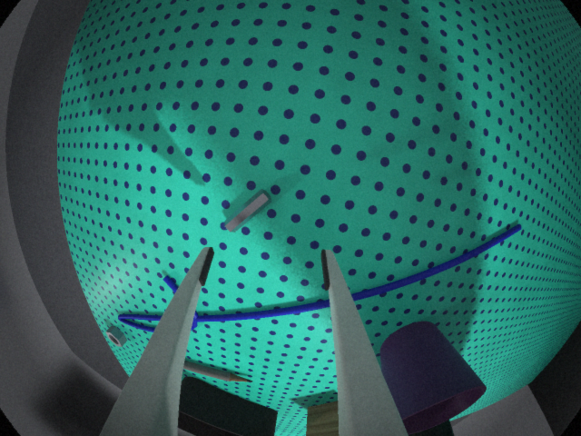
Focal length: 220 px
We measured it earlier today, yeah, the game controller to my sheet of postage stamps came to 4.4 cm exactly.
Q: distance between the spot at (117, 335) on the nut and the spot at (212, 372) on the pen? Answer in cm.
13.8 centimetres or so.
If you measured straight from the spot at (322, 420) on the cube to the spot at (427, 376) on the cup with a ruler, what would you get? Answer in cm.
Estimated: 16.8 centimetres.
